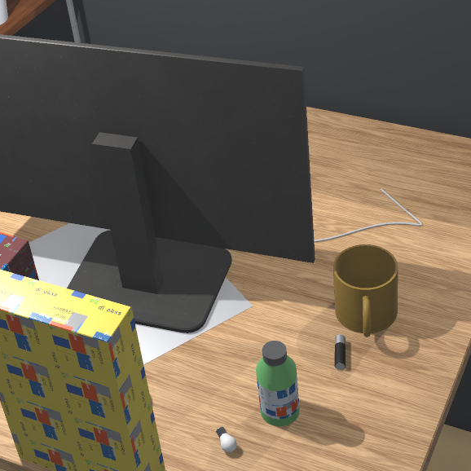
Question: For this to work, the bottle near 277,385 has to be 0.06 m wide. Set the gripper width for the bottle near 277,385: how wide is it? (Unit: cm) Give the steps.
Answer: Depth ≈ 140.0 cm
Endpoints: (258, 385), (297, 381)
Size in pixels = √((297 − 258)² + (385 − 381)²) = 39 px
Focal length ≈ 1130 px
Actual size = depth × size in pixels / focal length = 140.0 × 39 / 1130 = 4.8 cm
